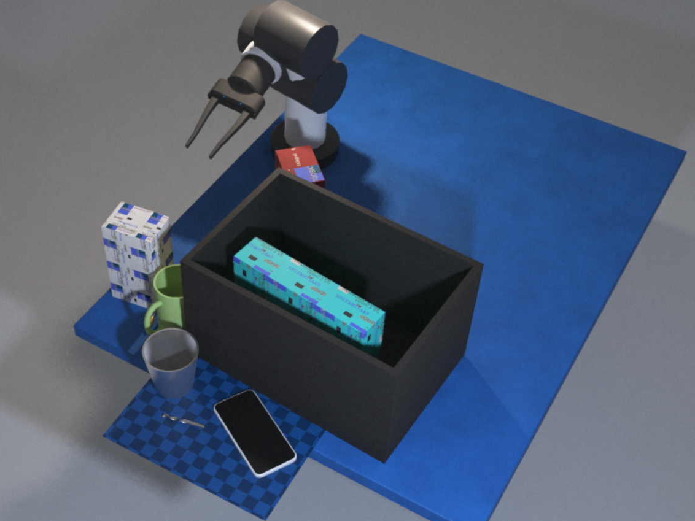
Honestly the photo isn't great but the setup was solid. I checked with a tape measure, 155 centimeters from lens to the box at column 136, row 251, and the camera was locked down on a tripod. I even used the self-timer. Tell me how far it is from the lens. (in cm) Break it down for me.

Distance = 155.0 cm (as stated)
Answer: 155.0 cm
